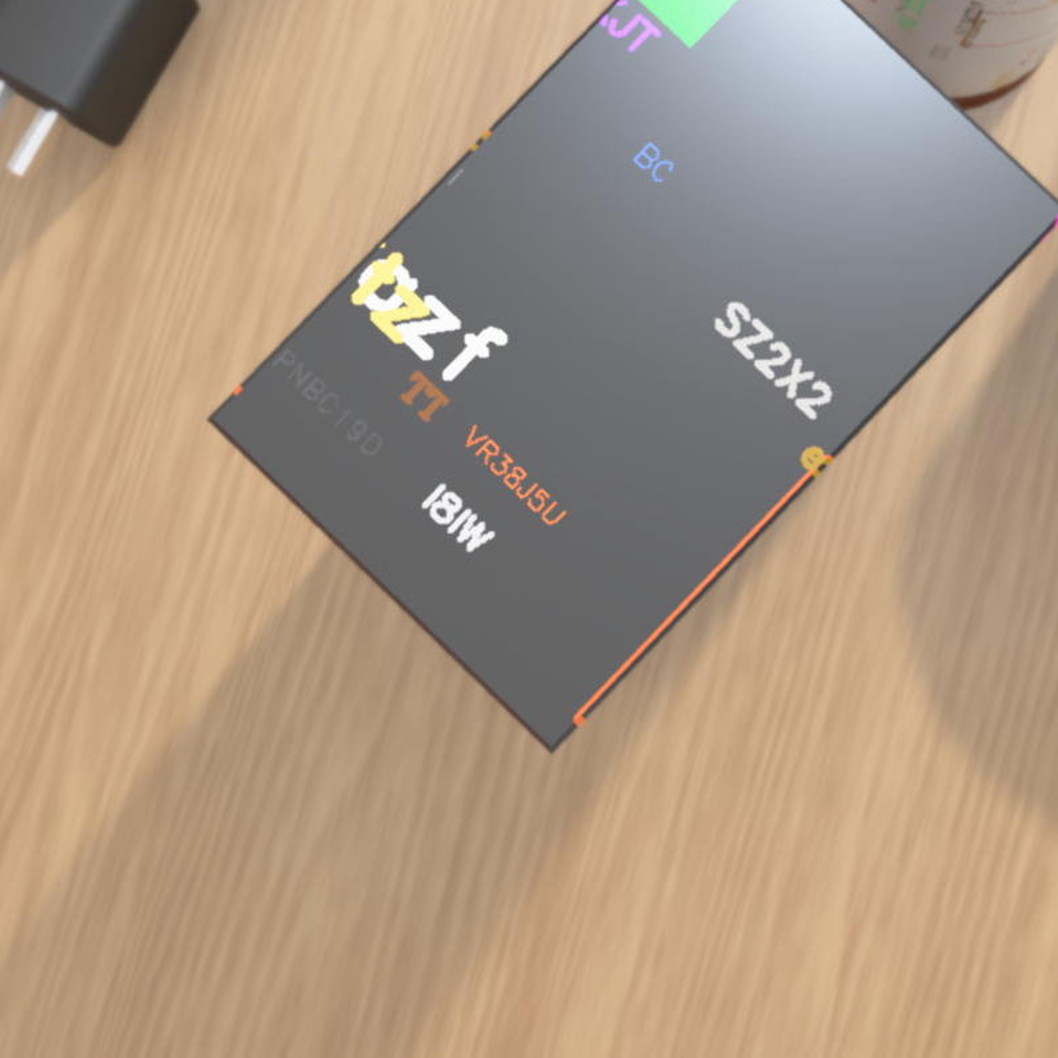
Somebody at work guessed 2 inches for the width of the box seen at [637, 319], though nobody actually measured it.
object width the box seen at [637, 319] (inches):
2.5
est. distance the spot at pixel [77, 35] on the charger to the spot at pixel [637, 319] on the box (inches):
7.3
